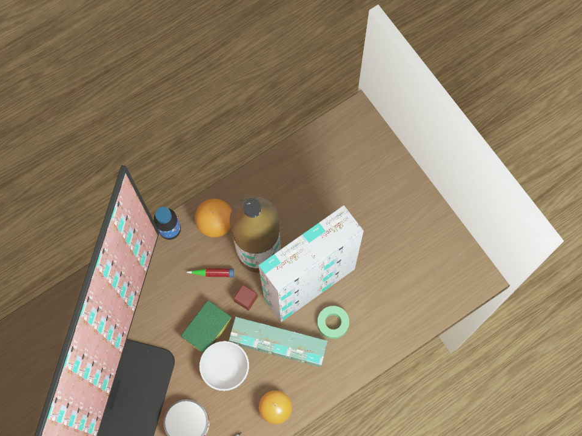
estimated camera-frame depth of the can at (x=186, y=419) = 1.89 meters
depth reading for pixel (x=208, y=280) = 2 meters
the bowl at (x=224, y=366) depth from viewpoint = 1.95 meters
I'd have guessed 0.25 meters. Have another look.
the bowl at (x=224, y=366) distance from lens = 1.95 meters
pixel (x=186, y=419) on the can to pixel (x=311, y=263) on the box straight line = 0.42 meters
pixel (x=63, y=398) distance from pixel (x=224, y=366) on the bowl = 0.49 meters
